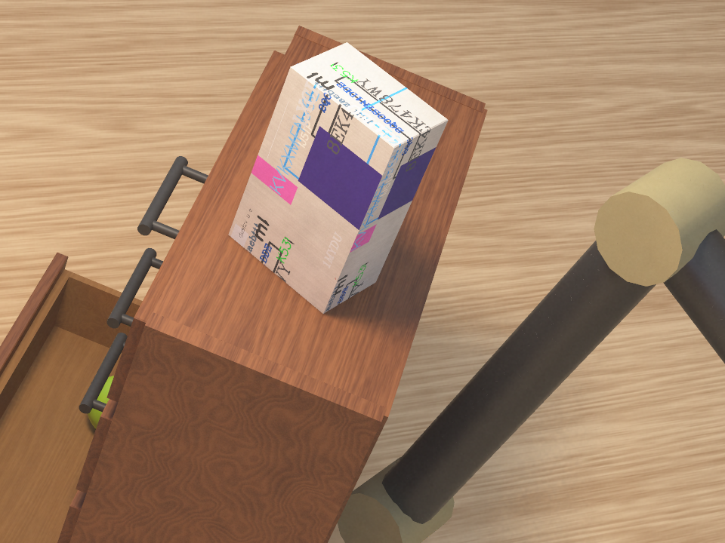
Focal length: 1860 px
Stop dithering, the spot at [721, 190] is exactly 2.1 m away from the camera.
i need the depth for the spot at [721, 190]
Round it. The camera is separated from the spot at [721, 190] by 2.1 m.
